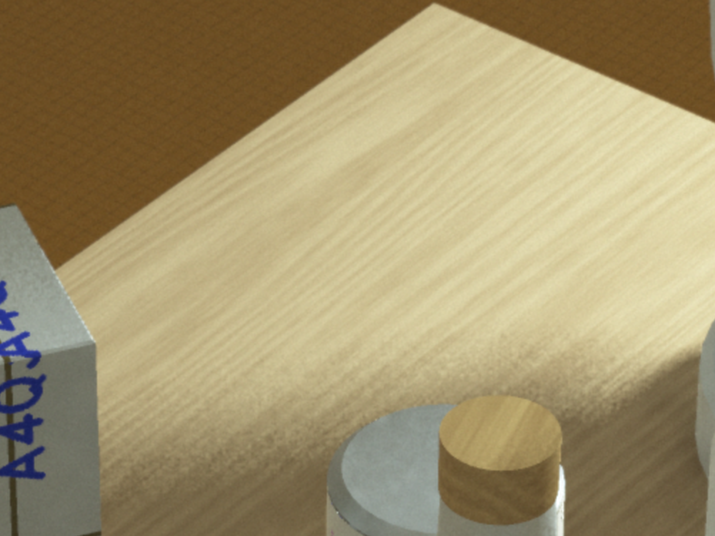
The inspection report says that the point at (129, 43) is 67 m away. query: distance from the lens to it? That 67 m doesn't fit this picture. I'd estimate 3.09 m.
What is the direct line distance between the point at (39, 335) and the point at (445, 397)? ~0.33 m
